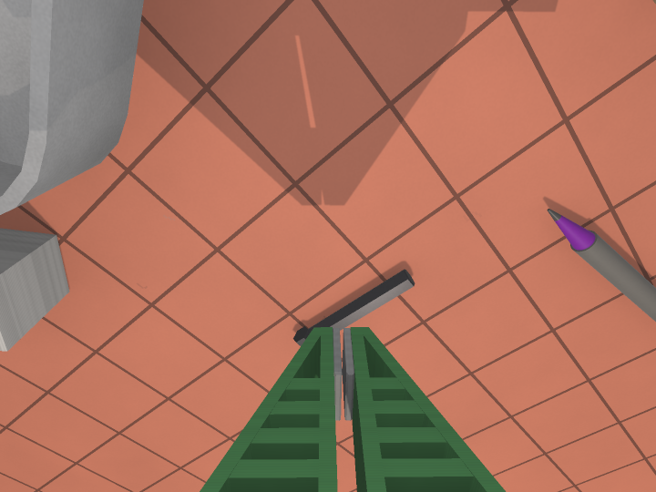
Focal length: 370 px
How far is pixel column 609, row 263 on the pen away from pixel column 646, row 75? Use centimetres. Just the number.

5.8

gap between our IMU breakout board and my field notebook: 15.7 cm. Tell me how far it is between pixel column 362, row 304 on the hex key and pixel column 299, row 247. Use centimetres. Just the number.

3.2

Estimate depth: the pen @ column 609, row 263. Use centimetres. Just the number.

12.6

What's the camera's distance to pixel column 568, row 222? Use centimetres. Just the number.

12.1

